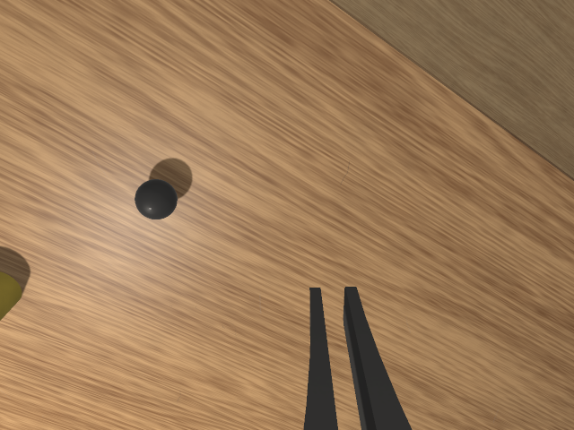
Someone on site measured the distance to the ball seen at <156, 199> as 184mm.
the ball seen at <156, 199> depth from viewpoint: 184mm
